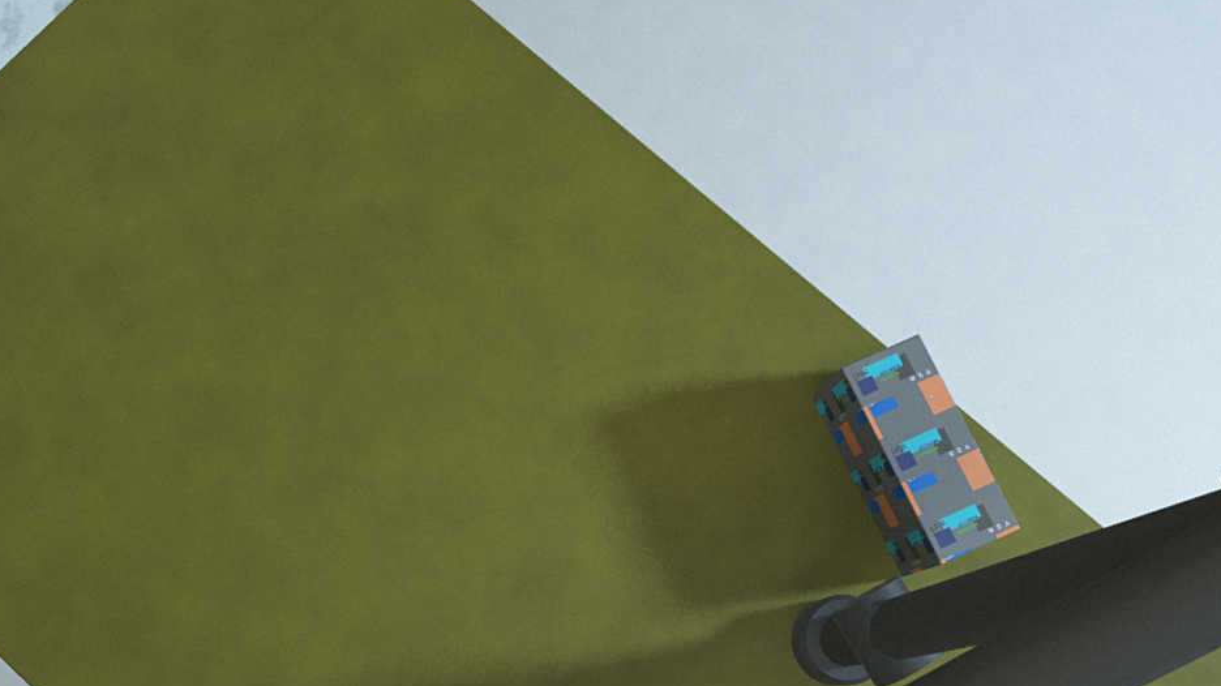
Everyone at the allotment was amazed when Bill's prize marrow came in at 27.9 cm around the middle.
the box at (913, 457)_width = 9.4 cm
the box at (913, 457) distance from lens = 86.9 cm
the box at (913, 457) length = 15.9 cm
